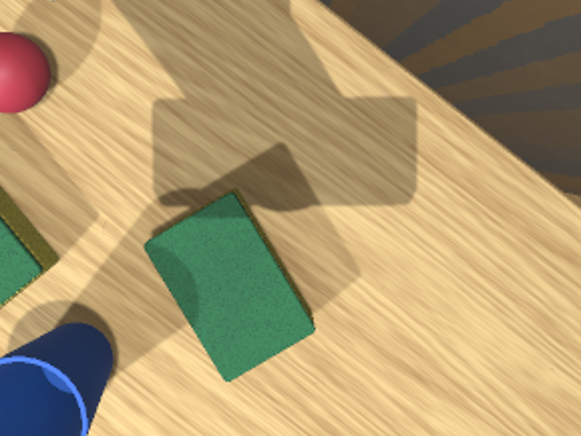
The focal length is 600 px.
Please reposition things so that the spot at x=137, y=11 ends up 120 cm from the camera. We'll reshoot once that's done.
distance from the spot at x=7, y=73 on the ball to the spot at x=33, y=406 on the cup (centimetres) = 23
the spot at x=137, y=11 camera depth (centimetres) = 43
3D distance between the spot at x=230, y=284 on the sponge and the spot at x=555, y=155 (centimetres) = 89
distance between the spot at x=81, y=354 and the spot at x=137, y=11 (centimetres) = 25
